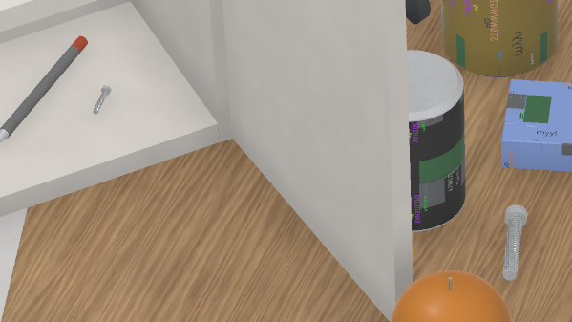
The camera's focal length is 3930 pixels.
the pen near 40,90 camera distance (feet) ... 9.3
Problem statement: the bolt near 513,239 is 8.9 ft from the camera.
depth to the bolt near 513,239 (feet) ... 8.9
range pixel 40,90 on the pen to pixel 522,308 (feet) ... 1.3
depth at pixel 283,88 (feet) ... 8.8
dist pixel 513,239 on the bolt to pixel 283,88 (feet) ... 0.6
